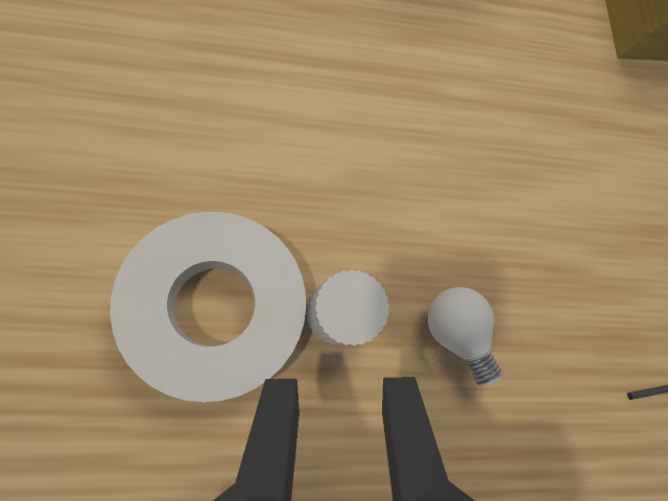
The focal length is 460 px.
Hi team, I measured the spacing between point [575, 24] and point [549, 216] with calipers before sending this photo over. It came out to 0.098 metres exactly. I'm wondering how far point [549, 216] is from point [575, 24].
0.098 metres.
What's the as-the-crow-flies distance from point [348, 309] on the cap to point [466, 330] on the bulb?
0.042 metres.
